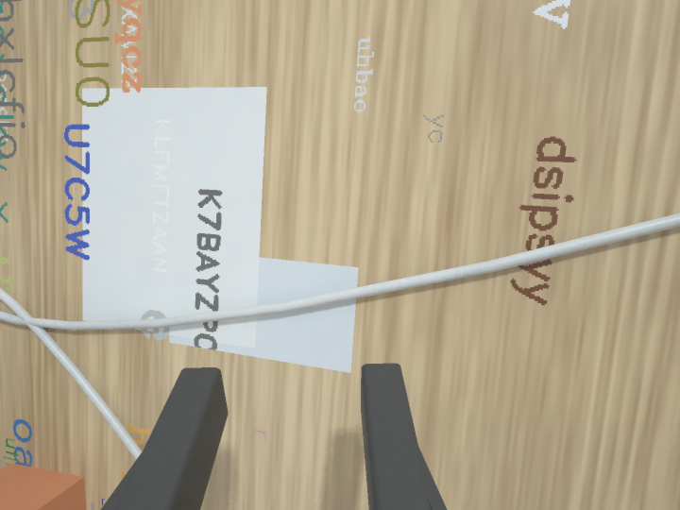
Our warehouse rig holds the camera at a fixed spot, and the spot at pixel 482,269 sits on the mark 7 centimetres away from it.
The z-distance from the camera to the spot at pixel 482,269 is 7 centimetres.
